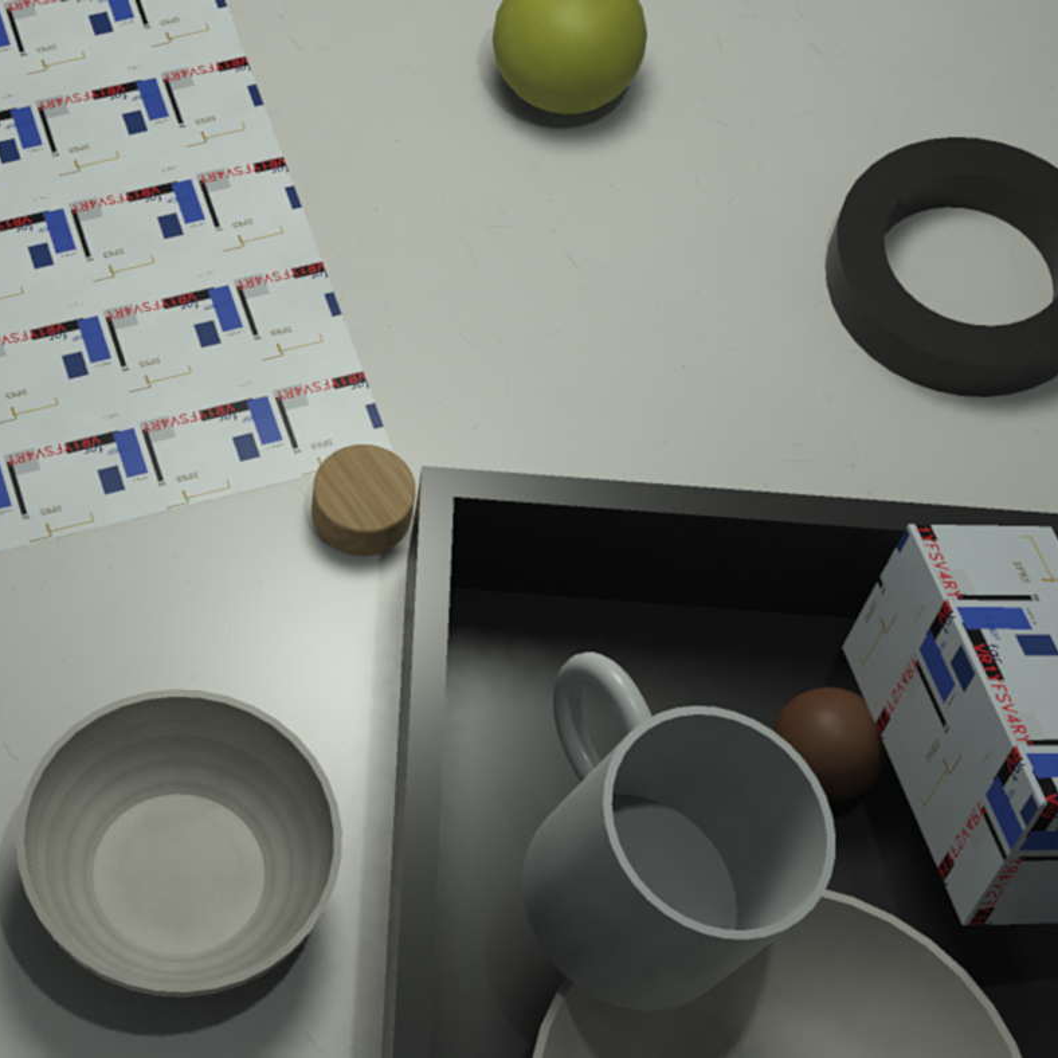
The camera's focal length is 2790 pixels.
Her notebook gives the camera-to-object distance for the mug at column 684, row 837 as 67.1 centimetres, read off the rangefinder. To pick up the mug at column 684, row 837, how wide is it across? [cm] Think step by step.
Depth ≈ 67.1 cm (your figure)
Edges: (556, 808), (806, 914)
Size in the image = √((806 − 556)² + (914 − 808)²) = 272 px
Physical size = depth × size in the image / focal length = 67.1 × 272 / 2790 = 6.5 cm
